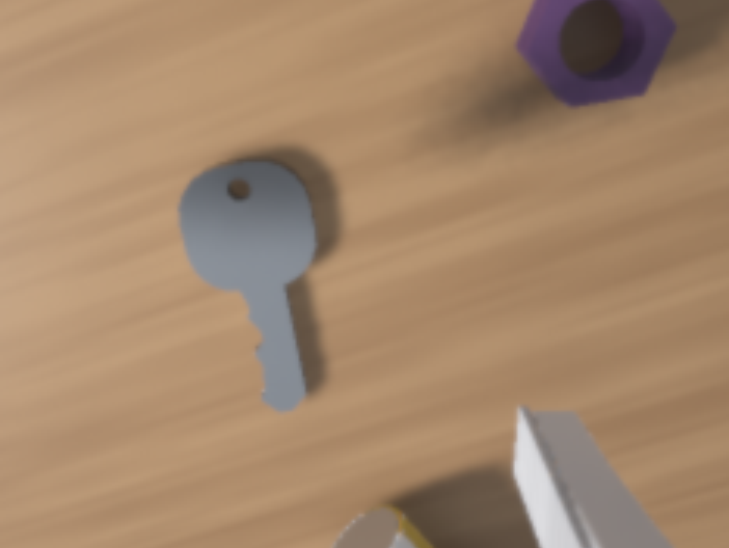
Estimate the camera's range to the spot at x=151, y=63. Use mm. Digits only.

133

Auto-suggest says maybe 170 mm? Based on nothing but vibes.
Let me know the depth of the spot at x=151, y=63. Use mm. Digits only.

133

